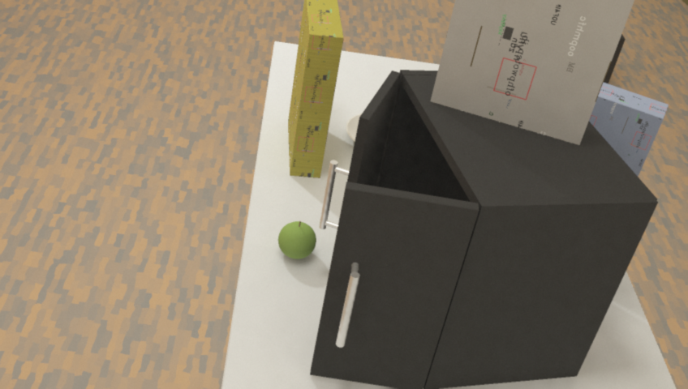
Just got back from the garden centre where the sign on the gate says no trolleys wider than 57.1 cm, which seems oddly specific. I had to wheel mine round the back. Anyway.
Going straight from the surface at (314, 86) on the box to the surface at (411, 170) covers 23.3 cm.
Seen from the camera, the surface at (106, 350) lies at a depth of 227.9 cm.
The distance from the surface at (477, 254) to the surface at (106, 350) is 155.8 cm.
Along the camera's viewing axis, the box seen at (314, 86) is 140 cm out.
